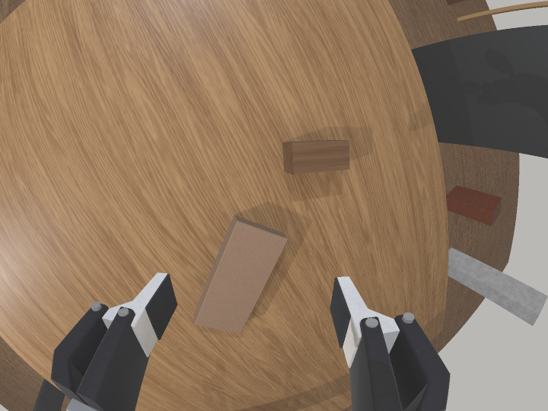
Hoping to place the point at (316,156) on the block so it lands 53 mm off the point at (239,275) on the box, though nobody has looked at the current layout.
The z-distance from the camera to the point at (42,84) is 150 mm.
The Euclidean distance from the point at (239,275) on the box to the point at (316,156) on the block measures 155 mm.
